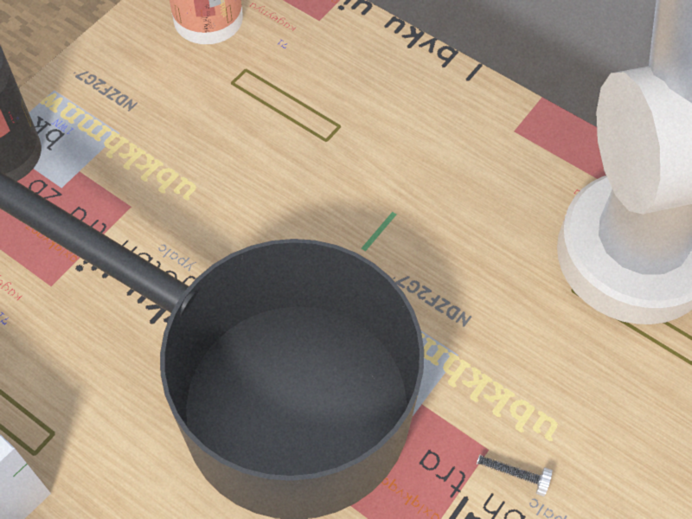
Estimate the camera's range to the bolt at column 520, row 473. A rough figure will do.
28 in
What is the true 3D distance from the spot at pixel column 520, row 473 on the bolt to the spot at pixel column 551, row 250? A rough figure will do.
8 in
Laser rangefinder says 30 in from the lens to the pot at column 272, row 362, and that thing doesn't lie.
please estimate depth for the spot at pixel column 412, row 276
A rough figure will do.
32 in
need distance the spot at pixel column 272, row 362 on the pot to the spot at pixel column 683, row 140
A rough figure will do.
13 in
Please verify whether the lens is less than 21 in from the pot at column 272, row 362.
no
